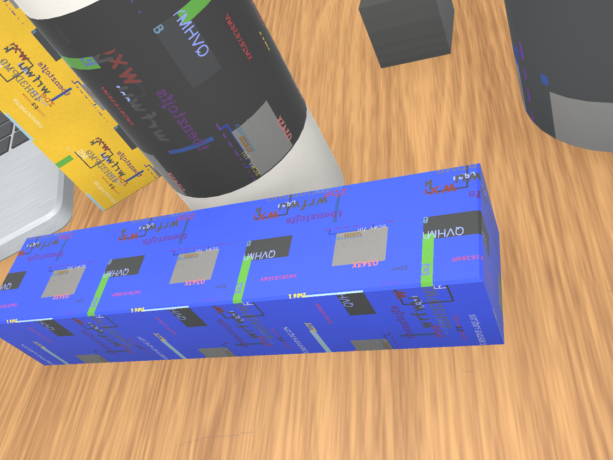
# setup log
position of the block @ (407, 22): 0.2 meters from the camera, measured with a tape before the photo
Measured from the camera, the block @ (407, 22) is 0.2 meters away.
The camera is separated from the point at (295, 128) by 0.16 meters.
